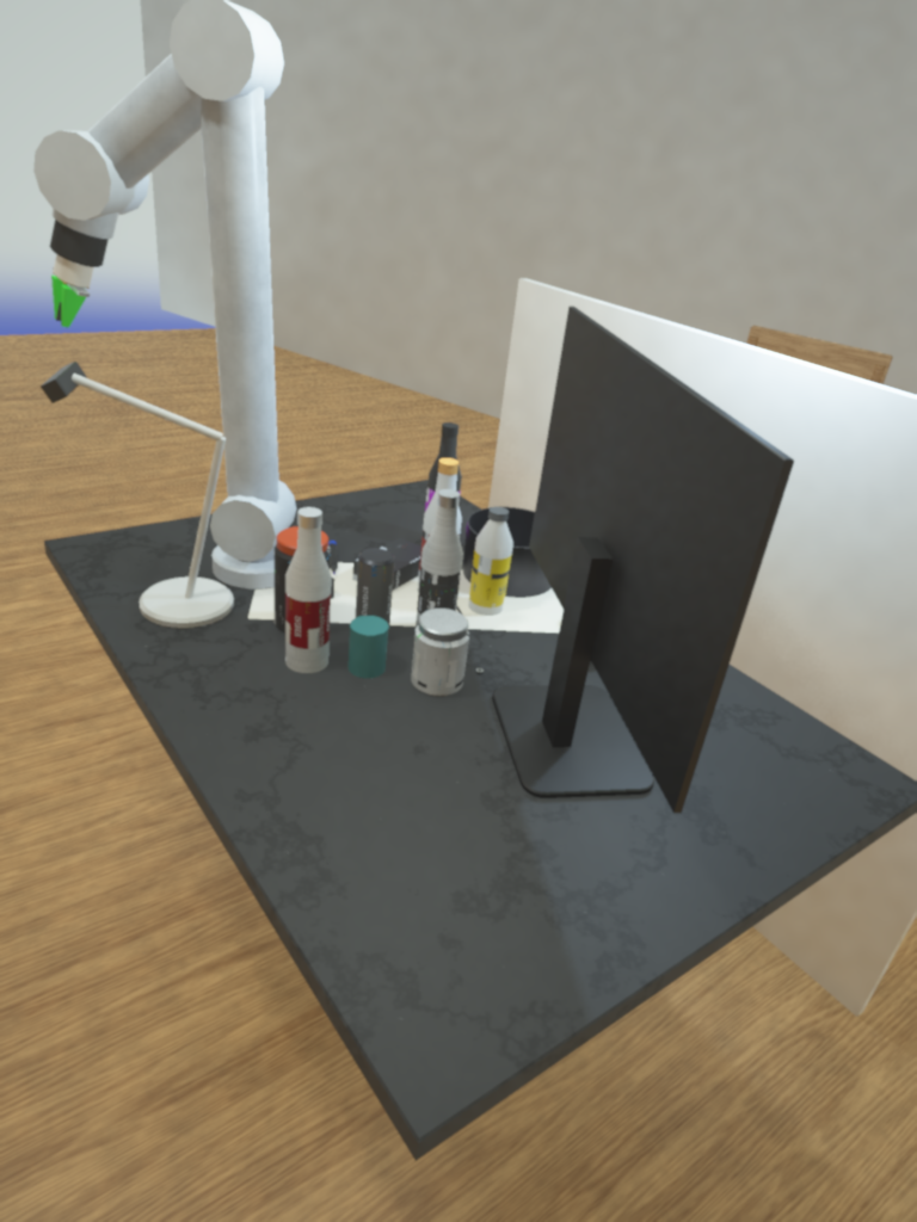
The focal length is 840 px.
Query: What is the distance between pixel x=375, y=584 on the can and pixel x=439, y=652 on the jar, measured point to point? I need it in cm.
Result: 16 cm
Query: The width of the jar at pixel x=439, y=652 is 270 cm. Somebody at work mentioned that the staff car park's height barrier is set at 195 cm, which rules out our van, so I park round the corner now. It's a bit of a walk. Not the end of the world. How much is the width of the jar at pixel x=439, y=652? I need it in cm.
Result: That 270 cm doesn't fit this picture. I'd estimate 7 cm.
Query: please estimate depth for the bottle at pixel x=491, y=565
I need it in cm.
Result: 131 cm
